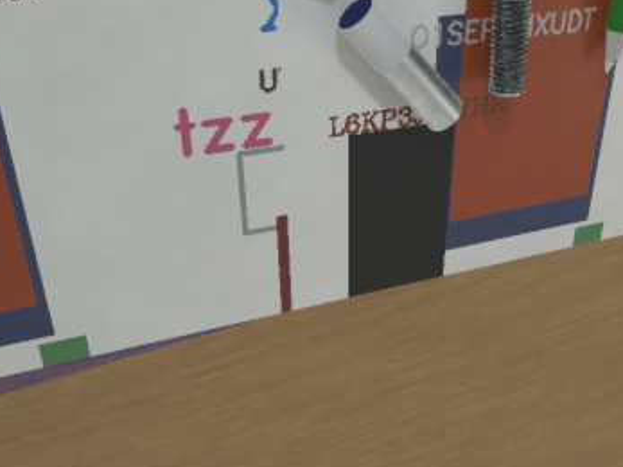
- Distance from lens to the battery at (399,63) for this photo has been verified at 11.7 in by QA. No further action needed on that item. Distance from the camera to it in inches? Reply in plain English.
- 11.7 in, as you mentioned.
